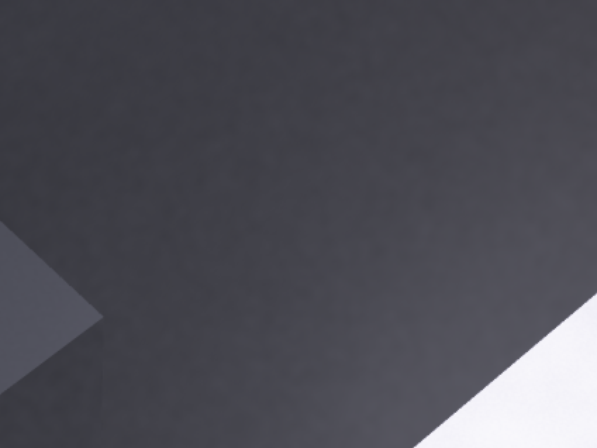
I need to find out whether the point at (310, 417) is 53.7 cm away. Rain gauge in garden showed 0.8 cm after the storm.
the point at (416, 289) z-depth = 45.5 cm
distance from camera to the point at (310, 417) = 45.7 cm
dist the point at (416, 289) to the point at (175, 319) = 8.1 cm
